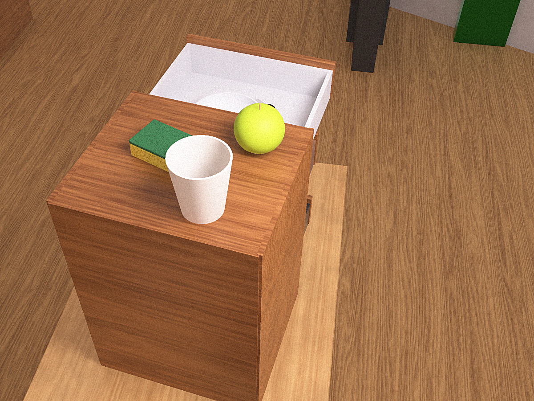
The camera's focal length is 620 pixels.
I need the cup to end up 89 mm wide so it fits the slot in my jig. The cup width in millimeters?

about 79 mm

